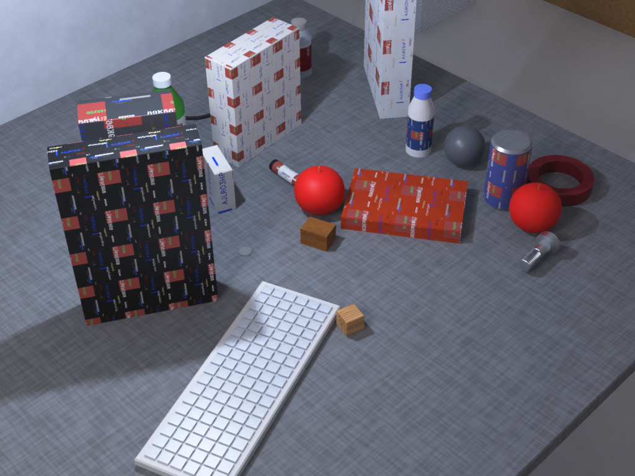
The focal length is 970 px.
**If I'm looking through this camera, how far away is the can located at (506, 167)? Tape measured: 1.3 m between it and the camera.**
1.3 m, as you mentioned.

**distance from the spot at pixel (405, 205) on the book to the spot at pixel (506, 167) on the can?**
0.15 m

